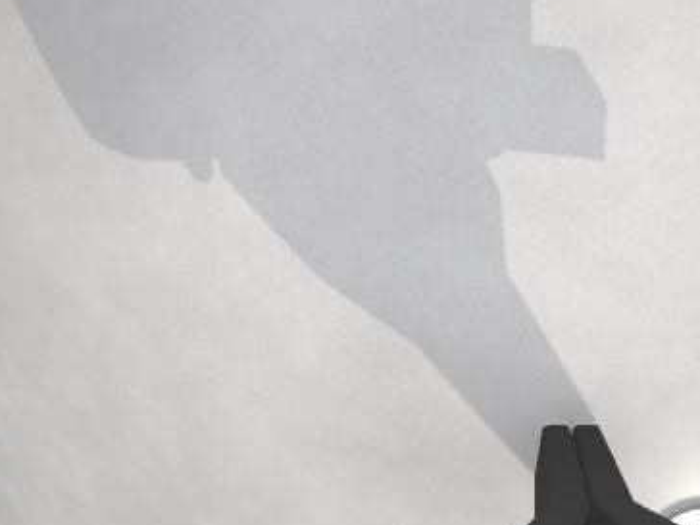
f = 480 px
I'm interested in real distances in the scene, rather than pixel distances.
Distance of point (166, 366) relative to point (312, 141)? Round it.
6 cm
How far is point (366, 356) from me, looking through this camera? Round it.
9 cm
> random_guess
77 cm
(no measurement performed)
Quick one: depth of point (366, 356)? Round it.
9 cm
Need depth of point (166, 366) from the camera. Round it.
11 cm
